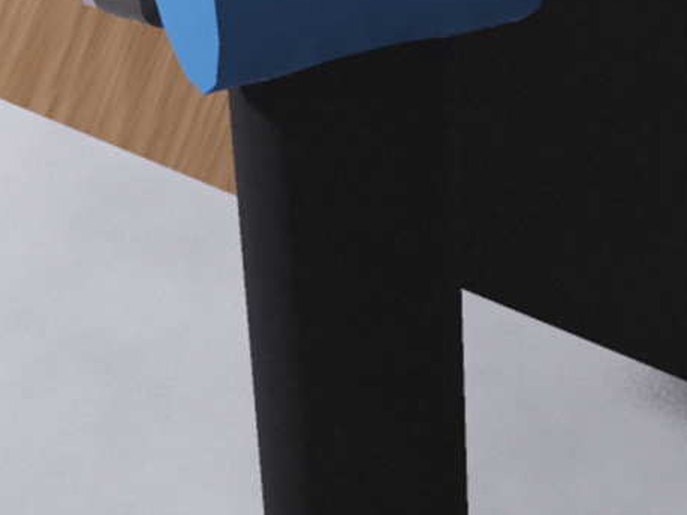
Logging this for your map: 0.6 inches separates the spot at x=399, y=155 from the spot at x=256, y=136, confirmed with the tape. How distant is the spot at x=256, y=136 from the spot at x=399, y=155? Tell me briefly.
I get 0.6 inches.
